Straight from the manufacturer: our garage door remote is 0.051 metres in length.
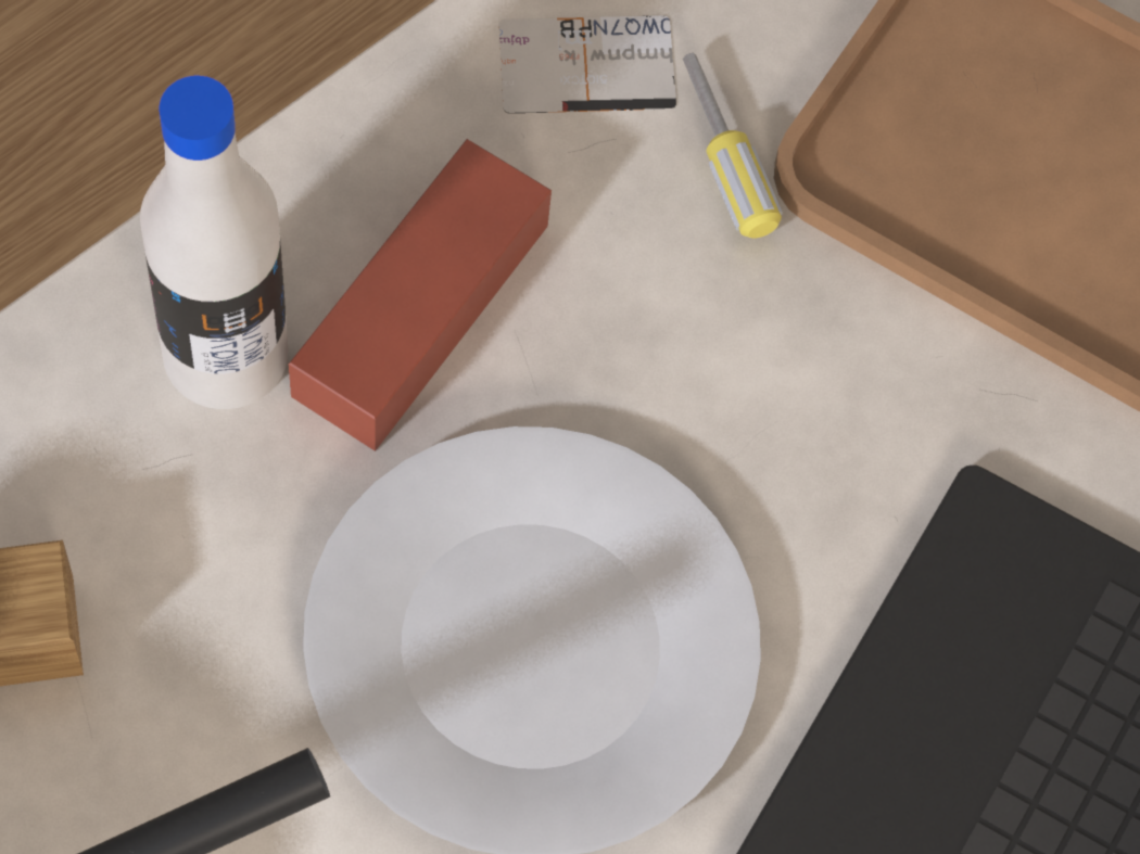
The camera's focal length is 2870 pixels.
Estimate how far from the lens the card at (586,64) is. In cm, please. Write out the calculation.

Physical span ≈ 8.6 cm
Edges: (501, 66), (673, 62)
Apparent span = √((673 − 501)² + (66 − 62)²) = 172 px
Distance = focal length × physical span / apparent span = 2870 × 8.6 / 172 = 143.5 cm
